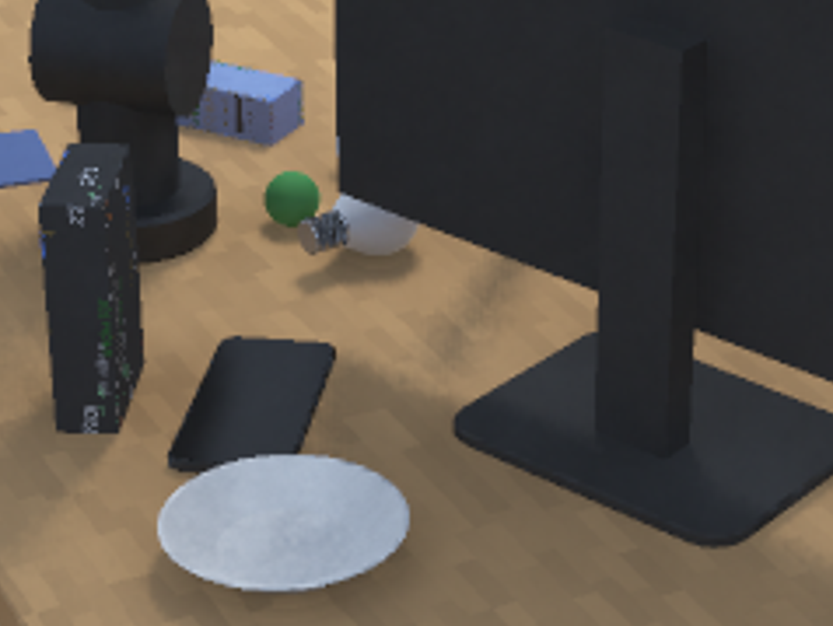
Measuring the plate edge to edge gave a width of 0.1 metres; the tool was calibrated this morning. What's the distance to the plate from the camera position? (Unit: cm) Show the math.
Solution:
Real size ≈ 10.0 cm (from the question)
Endpoints: (159, 524), (407, 524)
Size in pixels = 407 − 159 = 248 px
Focal length ≈ 2660 px
Distance = focal length × real size / size in pixels = 2660 × 10.0 / 248 = 107.3 cm
